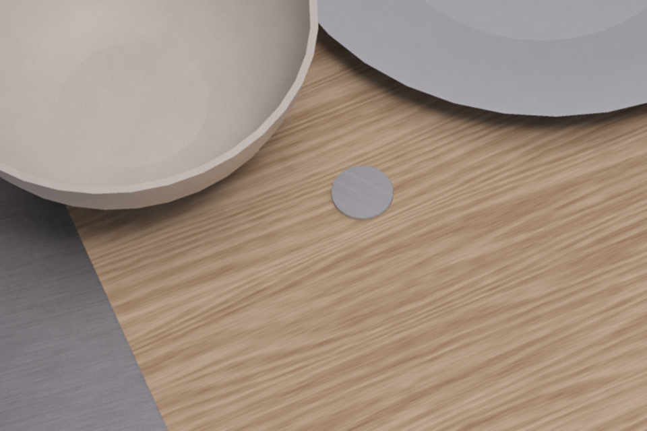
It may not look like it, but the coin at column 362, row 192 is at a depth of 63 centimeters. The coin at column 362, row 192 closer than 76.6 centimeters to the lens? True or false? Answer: True
